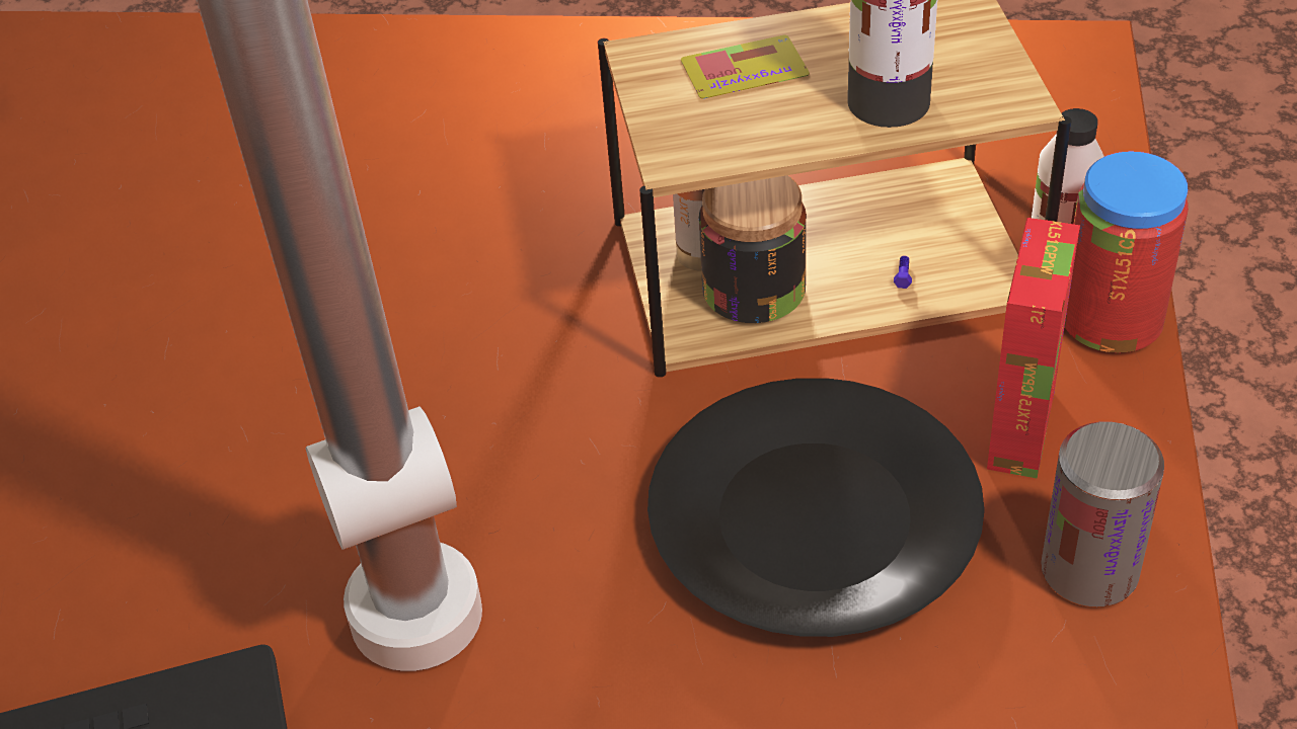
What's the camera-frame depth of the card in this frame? Roughly 1.34 meters
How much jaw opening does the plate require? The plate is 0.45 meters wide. 0.45 meters
